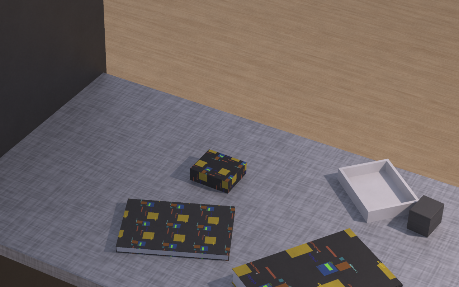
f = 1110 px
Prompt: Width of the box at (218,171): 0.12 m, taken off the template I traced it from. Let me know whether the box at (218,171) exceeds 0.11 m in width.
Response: Yes

